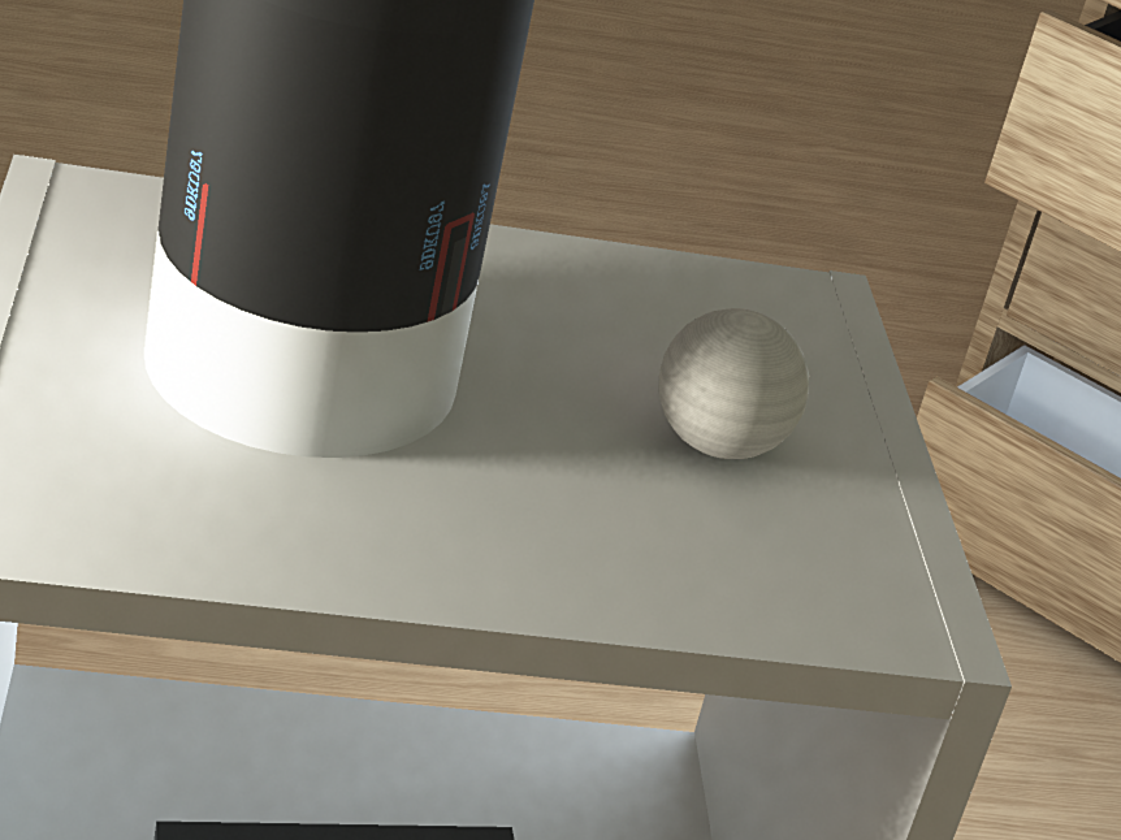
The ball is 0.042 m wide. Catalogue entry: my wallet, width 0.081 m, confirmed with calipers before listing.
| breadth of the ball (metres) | 0.042 |
